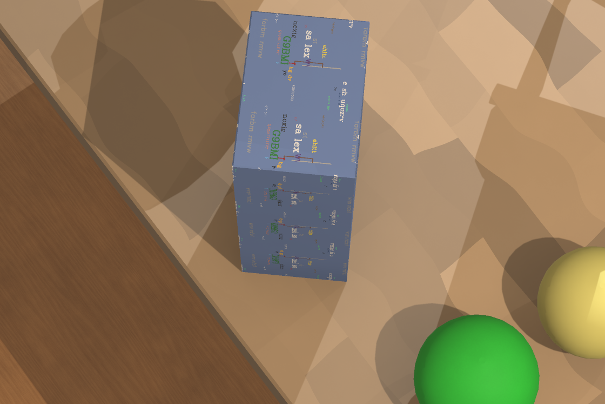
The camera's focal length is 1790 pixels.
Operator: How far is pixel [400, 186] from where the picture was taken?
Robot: Roughly 112.5 cm.
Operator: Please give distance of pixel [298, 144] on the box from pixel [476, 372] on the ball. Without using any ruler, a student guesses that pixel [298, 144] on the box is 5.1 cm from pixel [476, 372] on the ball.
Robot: Roughly 17.4 cm.
